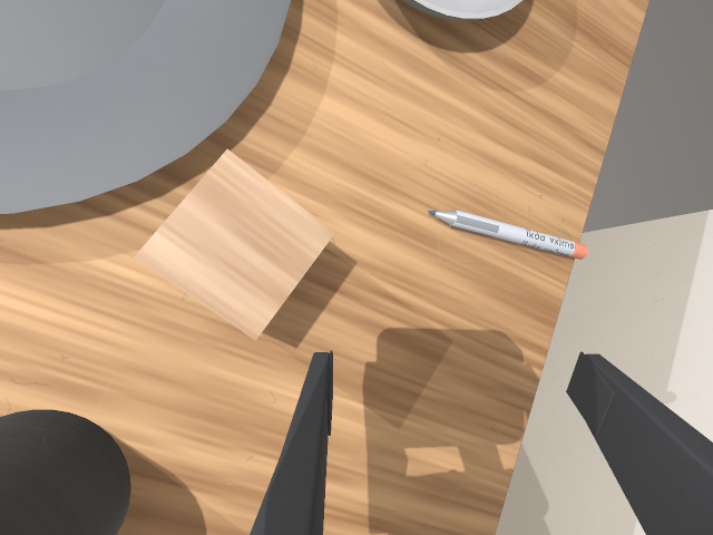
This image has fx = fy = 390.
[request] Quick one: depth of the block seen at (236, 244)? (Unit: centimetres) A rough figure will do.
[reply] Around 14 cm
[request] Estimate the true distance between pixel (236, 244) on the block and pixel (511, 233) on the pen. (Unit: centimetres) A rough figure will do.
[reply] Around 15 cm
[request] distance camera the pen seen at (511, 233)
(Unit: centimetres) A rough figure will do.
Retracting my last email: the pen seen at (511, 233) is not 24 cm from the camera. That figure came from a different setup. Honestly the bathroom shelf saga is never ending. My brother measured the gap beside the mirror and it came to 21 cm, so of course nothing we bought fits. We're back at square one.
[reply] Around 22 cm
